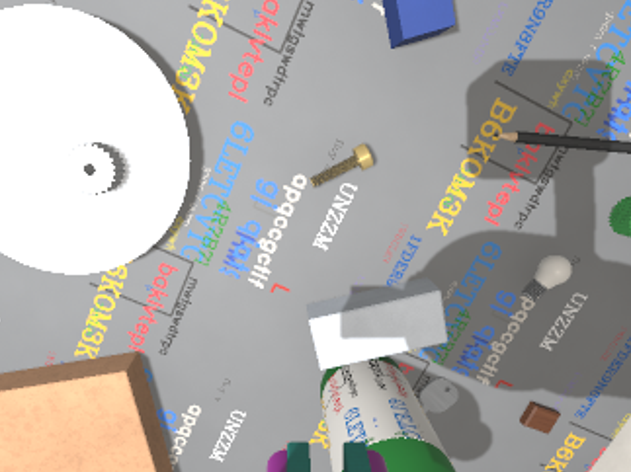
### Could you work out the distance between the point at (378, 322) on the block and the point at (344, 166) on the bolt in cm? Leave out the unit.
10.2

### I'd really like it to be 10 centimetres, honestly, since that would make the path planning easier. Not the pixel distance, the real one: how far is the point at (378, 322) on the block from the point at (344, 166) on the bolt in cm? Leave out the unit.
10.2

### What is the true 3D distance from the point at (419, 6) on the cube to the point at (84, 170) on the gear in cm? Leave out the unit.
20.9

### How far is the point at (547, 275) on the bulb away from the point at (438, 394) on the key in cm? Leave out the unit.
11.5

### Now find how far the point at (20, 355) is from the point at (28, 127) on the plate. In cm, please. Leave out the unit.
15.8

